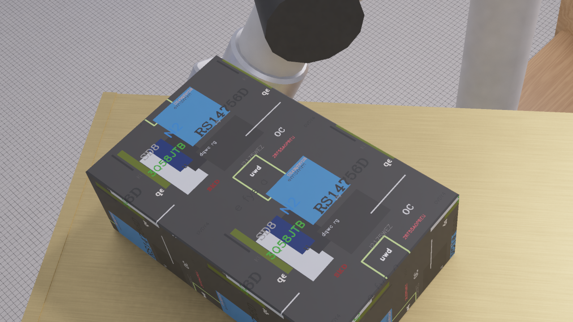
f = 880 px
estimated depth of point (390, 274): 39.2 cm
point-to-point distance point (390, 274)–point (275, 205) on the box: 6.6 cm
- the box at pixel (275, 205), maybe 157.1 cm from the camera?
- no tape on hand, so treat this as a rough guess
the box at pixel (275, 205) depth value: 42.1 cm
